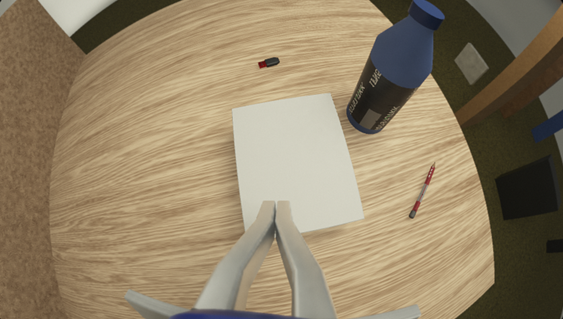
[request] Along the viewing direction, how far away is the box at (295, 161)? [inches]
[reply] 8 inches
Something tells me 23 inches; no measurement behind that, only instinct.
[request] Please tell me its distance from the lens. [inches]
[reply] 8 inches
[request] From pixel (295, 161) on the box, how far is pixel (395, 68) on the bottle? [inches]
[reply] 5 inches
